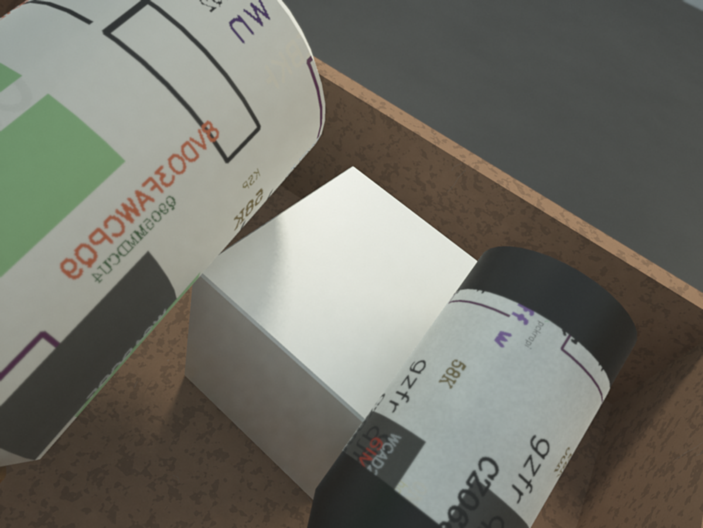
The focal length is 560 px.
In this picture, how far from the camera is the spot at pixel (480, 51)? 46.4 centimetres
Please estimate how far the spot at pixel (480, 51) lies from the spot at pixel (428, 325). 35.4 centimetres
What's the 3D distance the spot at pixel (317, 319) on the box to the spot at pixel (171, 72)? 8 centimetres
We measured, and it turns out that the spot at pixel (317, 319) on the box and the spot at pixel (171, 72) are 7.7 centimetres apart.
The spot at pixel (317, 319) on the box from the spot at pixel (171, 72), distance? 7.7 centimetres
